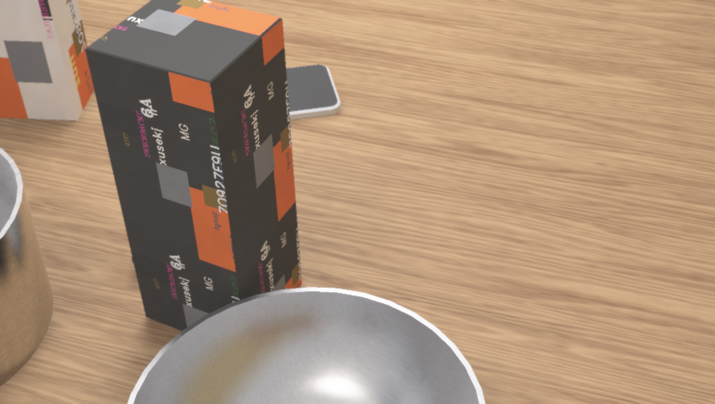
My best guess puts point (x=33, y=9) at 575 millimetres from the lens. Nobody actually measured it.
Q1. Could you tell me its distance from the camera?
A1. 723 millimetres

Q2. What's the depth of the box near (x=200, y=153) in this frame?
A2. 495 millimetres

